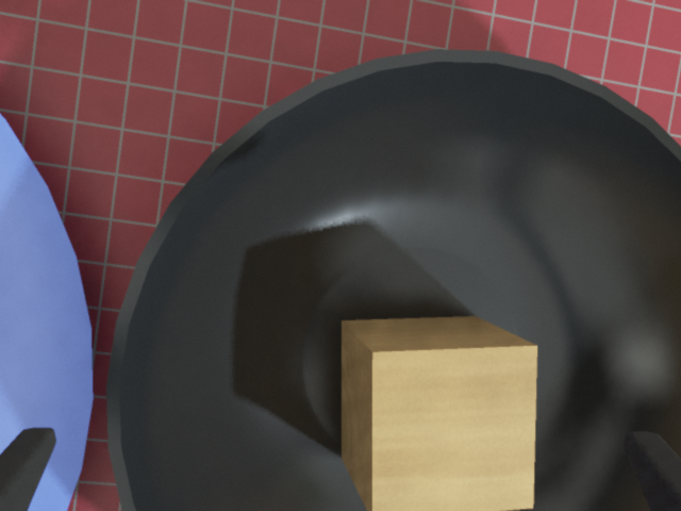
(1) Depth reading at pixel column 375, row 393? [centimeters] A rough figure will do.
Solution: 18 centimetres
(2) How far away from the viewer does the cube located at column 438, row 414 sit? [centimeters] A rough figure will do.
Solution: 18 centimetres
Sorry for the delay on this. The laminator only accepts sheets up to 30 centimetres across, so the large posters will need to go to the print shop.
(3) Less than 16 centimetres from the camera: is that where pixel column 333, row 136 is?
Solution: no
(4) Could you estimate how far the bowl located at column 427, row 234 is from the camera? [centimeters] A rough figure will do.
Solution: 23 centimetres
